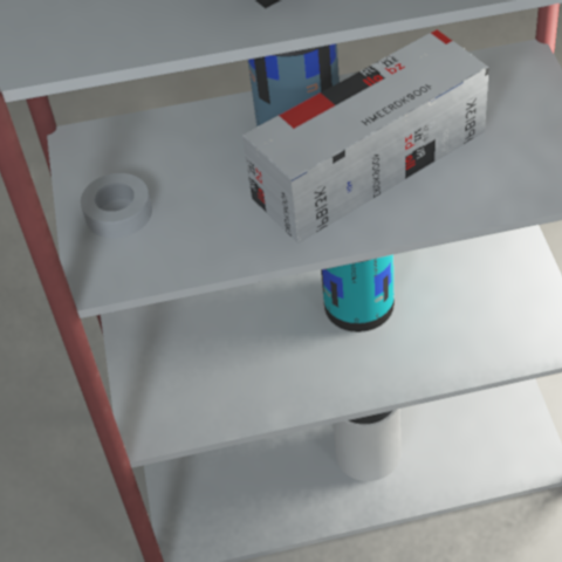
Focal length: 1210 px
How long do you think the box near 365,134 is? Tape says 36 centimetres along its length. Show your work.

True size = 36.0 cm (your figure)
So the length is 36.0 cm.
